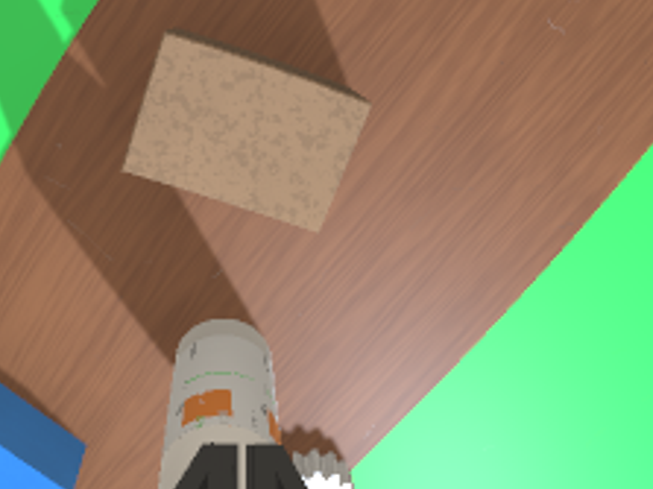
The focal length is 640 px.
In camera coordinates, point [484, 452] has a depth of 32.4 centimetres.
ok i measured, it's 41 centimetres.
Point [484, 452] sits 41 centimetres from the camera.
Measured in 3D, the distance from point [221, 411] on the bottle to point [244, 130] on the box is 11.9 centimetres.
